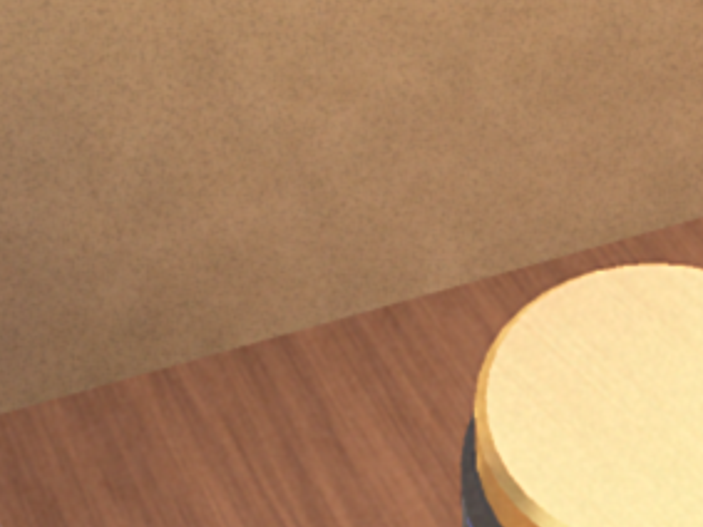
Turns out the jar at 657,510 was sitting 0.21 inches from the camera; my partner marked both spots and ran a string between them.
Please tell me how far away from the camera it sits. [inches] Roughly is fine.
Roughly 11 inches. The 0.21 inches figure must have the wrong number or unit.
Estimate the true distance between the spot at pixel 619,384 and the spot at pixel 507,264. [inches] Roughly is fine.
about 8 inches
